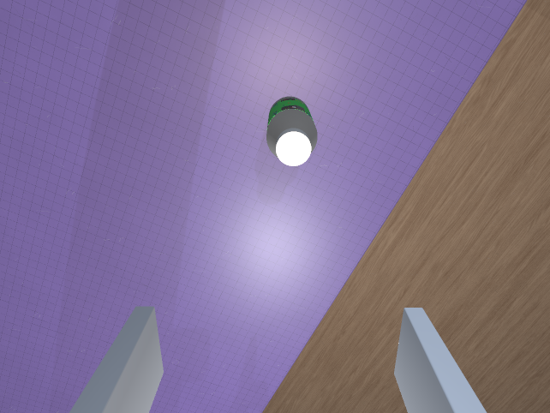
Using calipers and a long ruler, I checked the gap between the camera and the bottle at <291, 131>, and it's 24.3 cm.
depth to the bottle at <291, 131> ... 24.3 cm
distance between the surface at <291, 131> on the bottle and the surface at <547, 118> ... 91.5 cm
